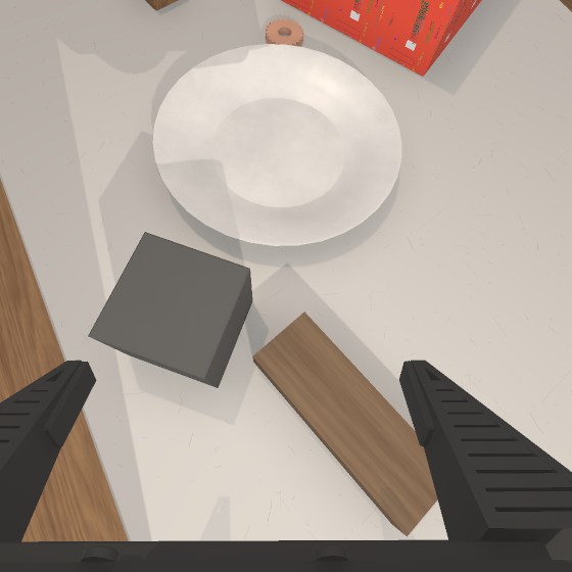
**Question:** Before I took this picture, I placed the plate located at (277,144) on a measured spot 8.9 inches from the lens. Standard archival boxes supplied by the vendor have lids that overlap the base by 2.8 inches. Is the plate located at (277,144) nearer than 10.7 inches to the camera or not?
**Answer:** Yes

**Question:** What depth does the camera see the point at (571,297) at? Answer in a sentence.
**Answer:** The distance between the lens and the point at (571,297) is 8.1 inches.

